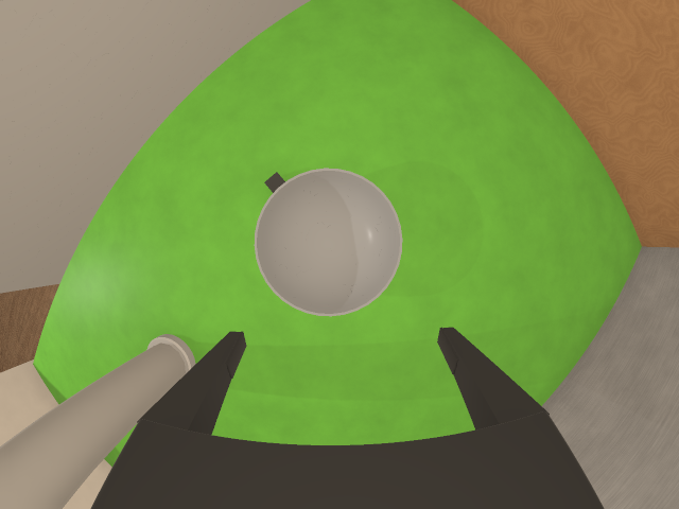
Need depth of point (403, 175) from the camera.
Around 38.9 cm
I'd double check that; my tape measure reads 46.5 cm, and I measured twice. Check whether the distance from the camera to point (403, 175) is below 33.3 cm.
No
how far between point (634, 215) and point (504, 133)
Around 47.5 cm
